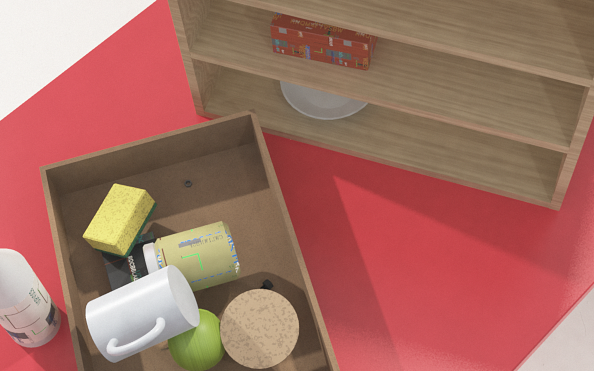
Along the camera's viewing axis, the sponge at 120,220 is 131.4 centimetres out.
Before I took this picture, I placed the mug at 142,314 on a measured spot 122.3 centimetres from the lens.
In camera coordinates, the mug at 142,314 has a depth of 122.3 centimetres.
